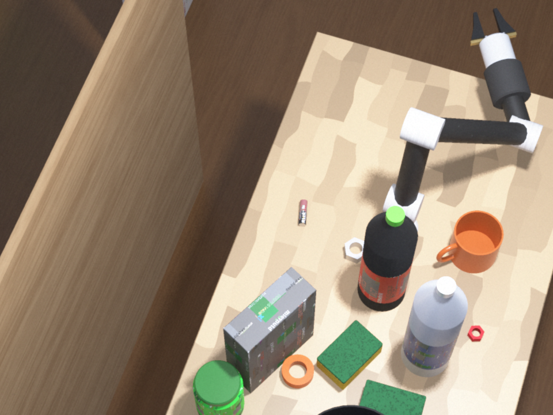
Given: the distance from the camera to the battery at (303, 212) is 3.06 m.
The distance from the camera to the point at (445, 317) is 2.6 m.
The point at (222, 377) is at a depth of 2.72 m.
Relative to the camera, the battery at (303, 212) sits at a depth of 3.06 m.
